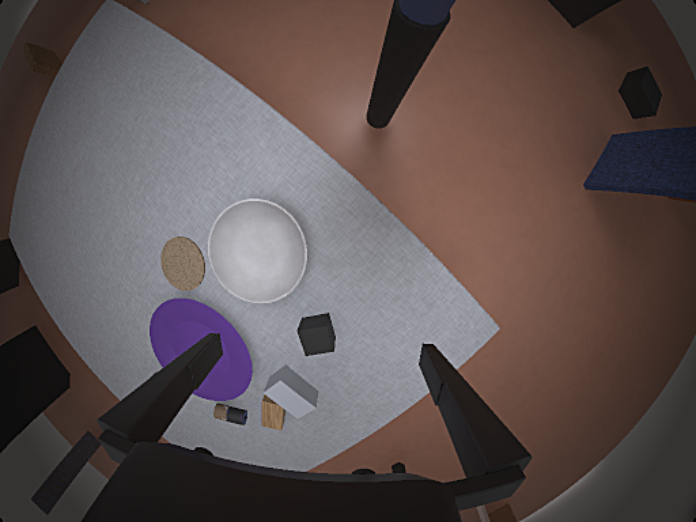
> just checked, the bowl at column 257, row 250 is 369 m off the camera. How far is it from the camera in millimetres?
About 369mm, going by the photo. Is 369 m a typo?
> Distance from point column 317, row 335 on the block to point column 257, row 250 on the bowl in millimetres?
Around 145mm.
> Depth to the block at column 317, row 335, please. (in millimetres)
Around 357mm.
